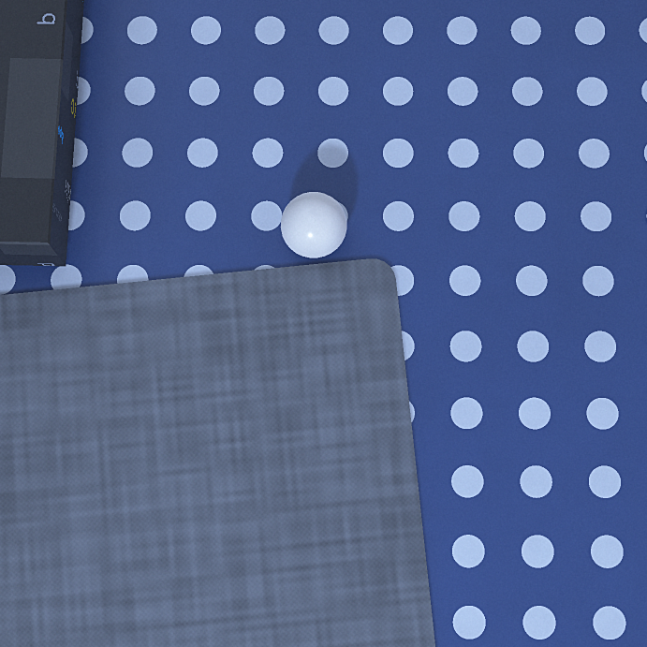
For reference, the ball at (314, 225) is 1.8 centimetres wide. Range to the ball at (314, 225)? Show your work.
Physical span = 1.8 cm (your figure)
Edges: (281, 224), (345, 224)
Apparent span = 345 - 281 = 64 px
Focal length: about 1740 px
Depth = focal length * physical span / apparent span = 1740 * 1.8 / 64 = 48.9 cm
